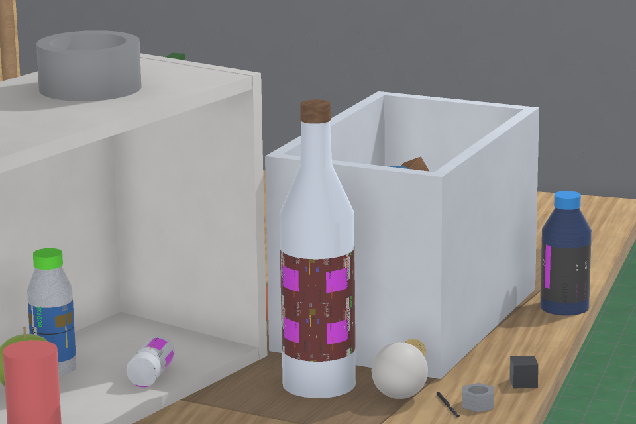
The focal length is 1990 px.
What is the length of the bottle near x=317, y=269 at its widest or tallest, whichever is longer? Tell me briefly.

It's about 0.31 metres long.

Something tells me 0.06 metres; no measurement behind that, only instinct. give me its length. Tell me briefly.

About 0.31 metres.

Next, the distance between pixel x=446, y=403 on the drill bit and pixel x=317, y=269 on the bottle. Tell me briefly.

Somewhere around 0.19 metres.

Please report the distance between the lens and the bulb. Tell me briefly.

Its depth is about 2 metres.

